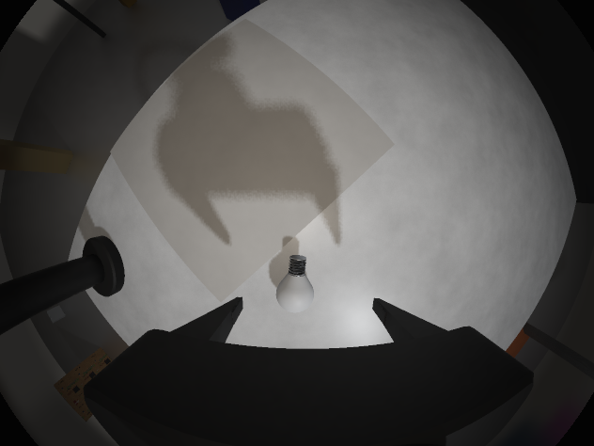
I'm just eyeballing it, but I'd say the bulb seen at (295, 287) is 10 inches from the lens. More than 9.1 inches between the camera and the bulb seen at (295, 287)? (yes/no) no
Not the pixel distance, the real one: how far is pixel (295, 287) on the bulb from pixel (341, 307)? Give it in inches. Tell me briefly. From pixel (295, 287) on the bulb to pixel (341, 307) it is 2.9 inches.
